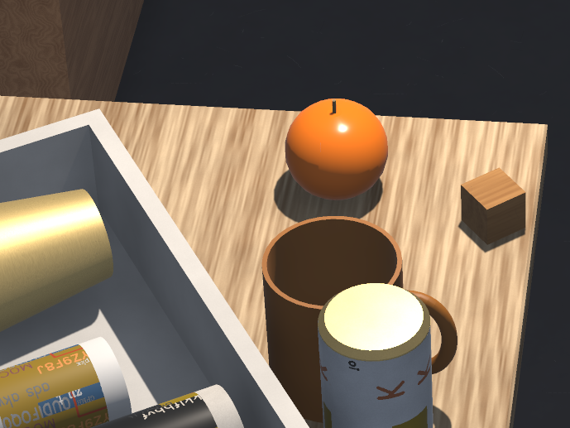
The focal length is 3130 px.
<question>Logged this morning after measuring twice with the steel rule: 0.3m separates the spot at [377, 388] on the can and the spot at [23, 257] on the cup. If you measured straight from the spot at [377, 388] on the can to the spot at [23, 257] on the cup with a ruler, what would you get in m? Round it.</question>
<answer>0.3m.</answer>
